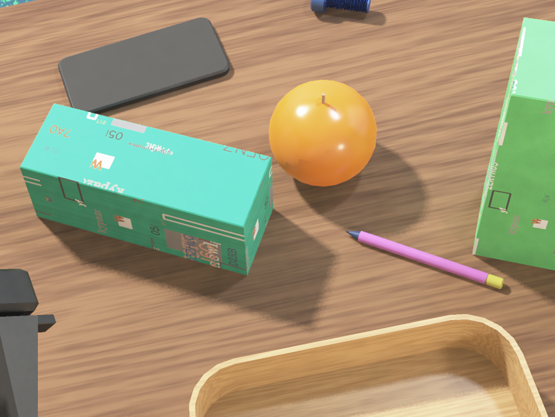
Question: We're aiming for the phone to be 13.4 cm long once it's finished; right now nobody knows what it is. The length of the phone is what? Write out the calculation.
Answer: Distance from the camera: about 98.3 cm
Edges: (65, 90), (220, 43)
Size in the image = sqrt((220 - 65)^2 + (90 - 43)^2) = 162 px
Focal length: about 1130 px
True size = distance from the camera * size in the image / focal length = 98.3 * 162 / 1130 = 14.1 cm
